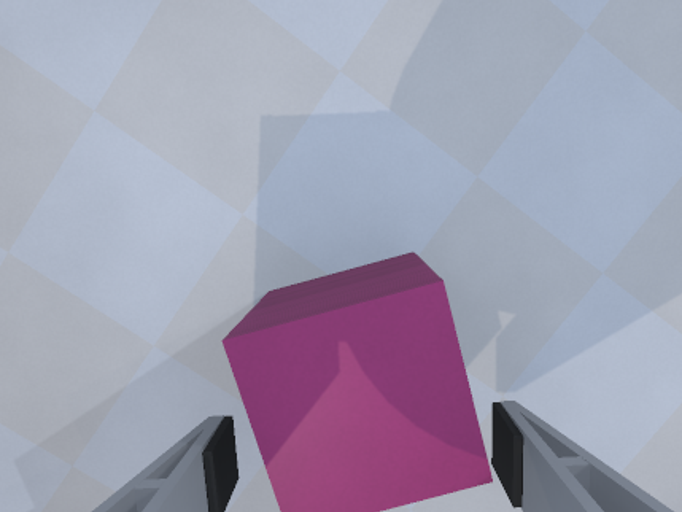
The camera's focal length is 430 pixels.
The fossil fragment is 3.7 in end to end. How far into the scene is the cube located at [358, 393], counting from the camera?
3.1 in
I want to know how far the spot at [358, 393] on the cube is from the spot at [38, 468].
4.4 in
